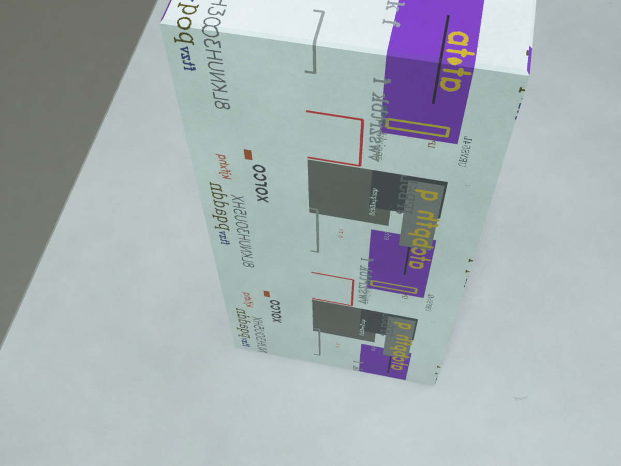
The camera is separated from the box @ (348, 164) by 207 millimetres.
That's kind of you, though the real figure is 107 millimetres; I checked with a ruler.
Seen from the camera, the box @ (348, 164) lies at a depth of 107 millimetres.
